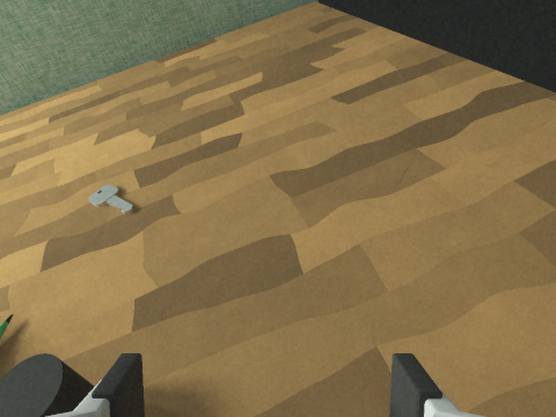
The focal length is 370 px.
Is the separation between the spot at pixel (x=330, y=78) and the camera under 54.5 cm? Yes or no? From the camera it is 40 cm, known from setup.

Yes

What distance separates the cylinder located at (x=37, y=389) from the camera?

15.5 cm

